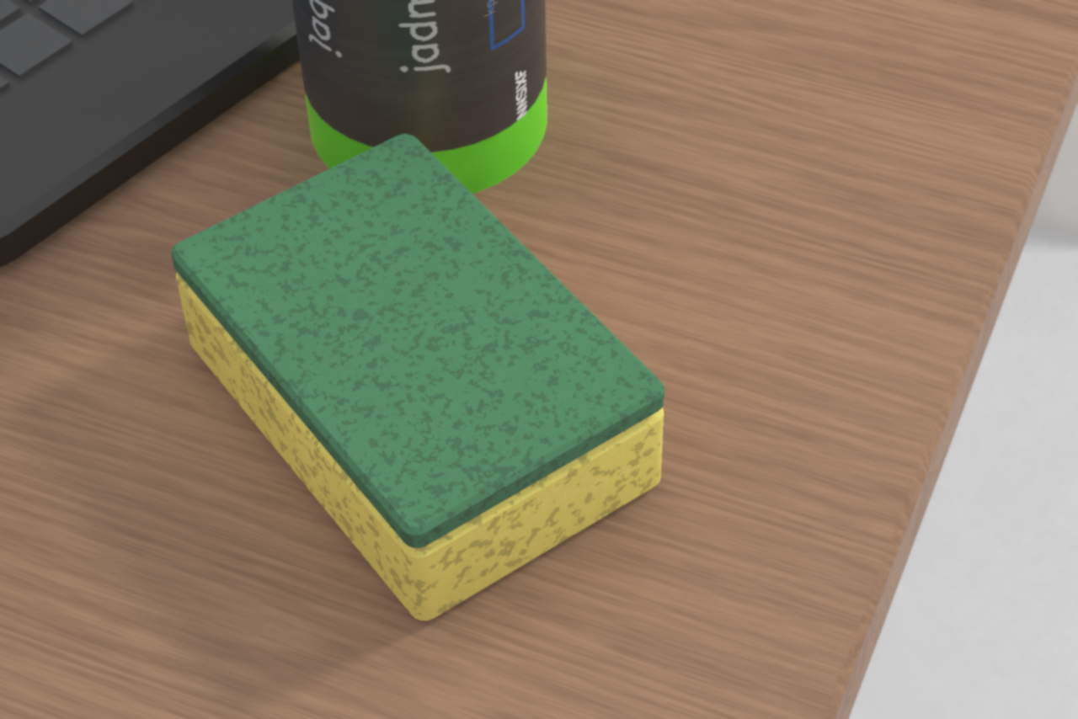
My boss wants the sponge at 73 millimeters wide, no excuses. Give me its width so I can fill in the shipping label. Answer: 64 millimeters.
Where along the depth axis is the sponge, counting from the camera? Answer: 394 millimeters.
